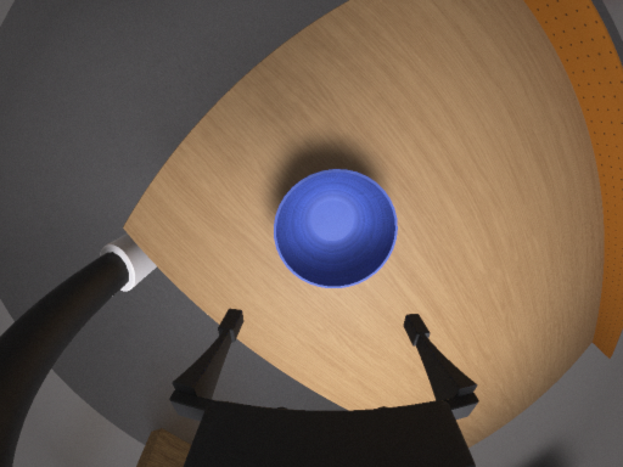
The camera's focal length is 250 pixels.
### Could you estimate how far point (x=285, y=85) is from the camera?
around 270 millimeters

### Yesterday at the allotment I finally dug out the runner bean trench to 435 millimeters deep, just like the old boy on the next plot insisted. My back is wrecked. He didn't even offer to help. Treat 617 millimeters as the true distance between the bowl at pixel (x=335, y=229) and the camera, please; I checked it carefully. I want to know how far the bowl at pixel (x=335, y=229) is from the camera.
617 millimeters

